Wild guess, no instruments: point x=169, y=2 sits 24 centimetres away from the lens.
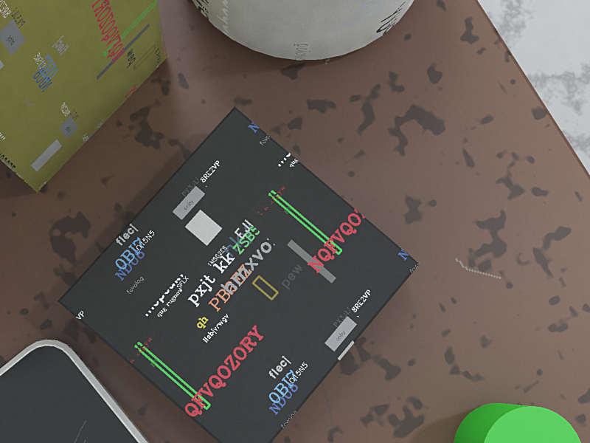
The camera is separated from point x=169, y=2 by 32 centimetres.
